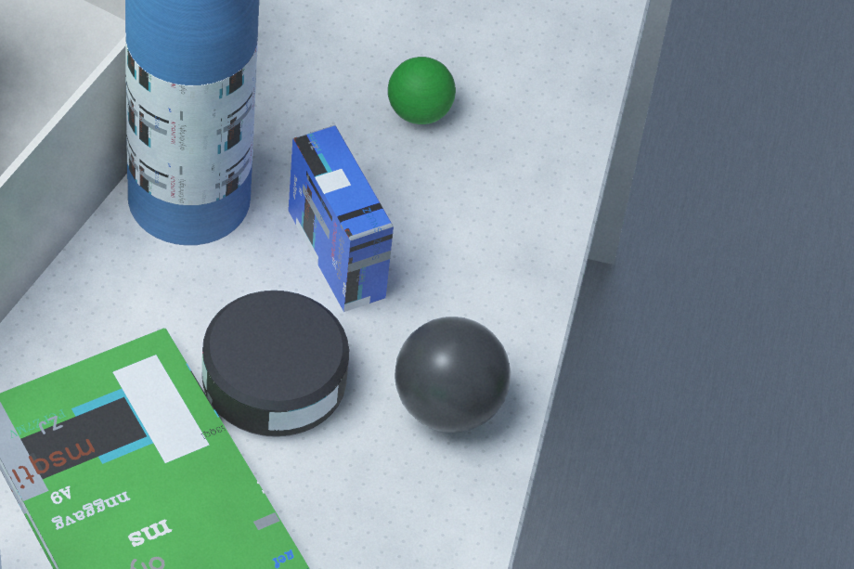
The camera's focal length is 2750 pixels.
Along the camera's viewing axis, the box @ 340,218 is 1.6 m out.
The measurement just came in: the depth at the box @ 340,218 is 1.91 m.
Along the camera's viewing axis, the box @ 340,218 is 1.91 m out.
